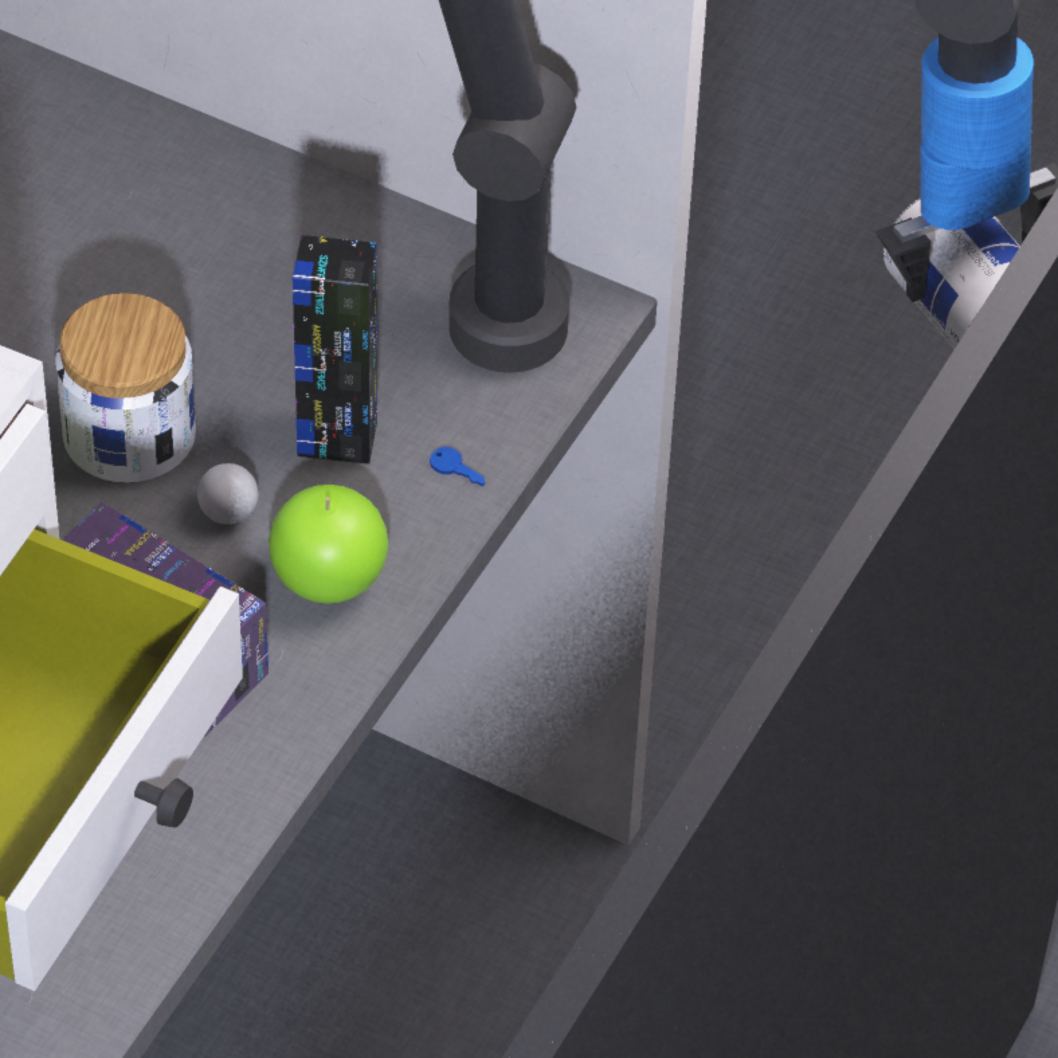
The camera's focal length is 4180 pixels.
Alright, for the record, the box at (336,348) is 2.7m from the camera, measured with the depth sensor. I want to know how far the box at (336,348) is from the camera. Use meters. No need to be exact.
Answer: 2.7m.
